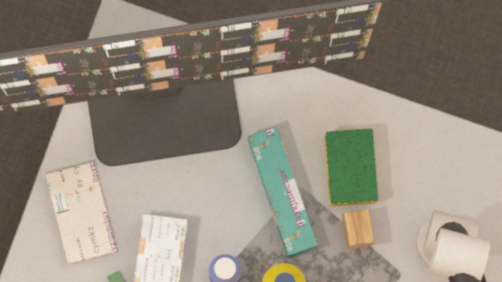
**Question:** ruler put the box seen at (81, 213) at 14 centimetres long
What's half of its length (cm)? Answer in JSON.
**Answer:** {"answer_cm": 7}

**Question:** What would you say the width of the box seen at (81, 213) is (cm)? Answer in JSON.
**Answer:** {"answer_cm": 7}

